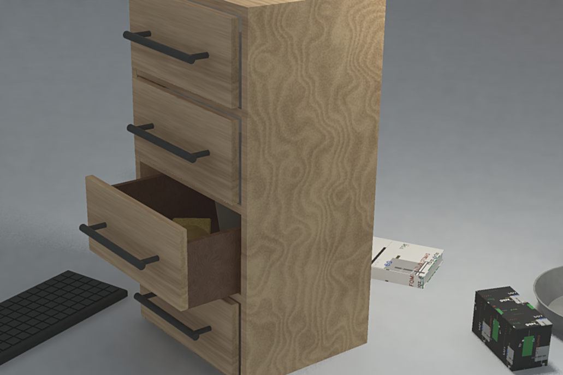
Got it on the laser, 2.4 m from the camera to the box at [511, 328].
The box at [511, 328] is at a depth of 2.4 m.
